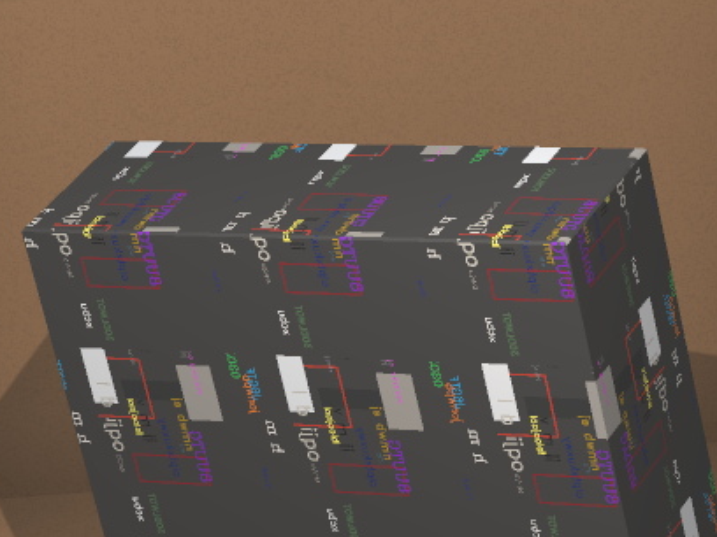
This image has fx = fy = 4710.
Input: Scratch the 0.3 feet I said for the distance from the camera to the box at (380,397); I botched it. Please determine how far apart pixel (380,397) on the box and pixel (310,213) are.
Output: About 0.2 feet, straight-line.
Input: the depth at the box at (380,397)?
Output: 4.7 feet, roughly.
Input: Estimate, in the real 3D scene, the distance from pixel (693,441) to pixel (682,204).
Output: About 1 foot, straight-line.
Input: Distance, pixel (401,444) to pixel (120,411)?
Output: The distance is about 0.3 feet.
